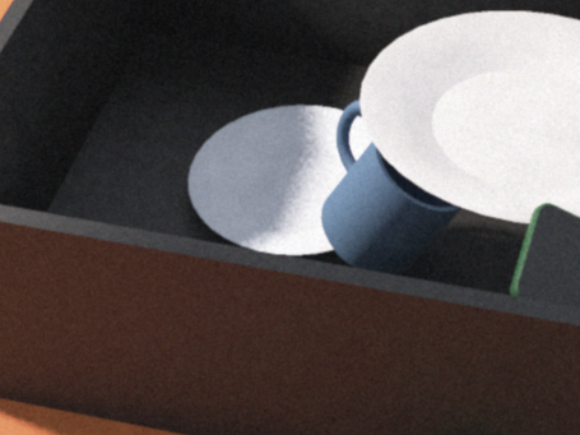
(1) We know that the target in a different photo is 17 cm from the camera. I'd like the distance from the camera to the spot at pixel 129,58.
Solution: Looks like 152.3 cm.
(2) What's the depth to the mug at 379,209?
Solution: I'd estimate 127.4 cm.
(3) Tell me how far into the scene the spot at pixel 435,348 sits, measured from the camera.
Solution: Close to 112.3 cm.
